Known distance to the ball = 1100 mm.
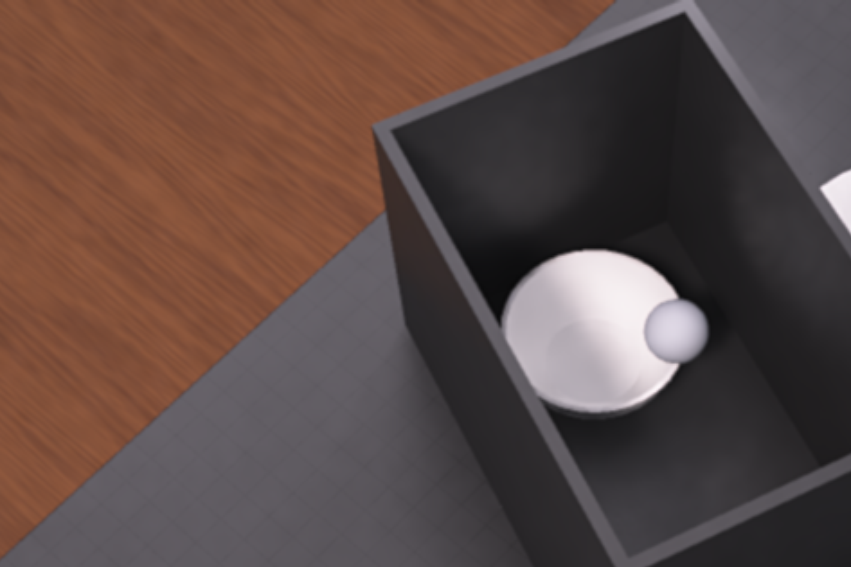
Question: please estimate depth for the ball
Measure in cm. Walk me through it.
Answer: Depth: about 110.0 cm (as stated)
Answer: 110.0 cm
